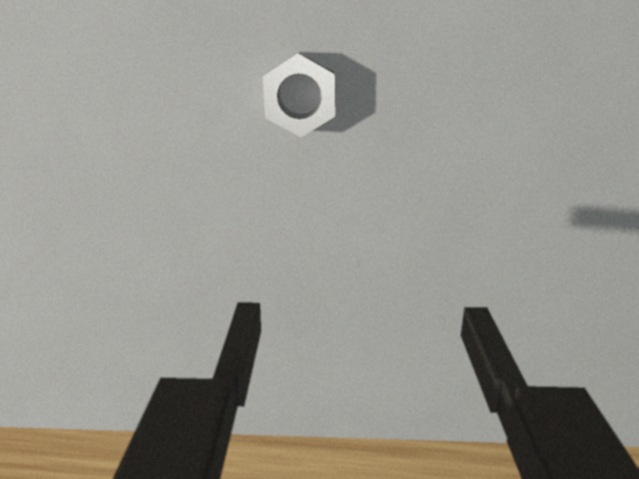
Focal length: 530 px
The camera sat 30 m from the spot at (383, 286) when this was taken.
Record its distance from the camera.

It looks closer to 29.8 cm, so I'd double-check that 30 m.

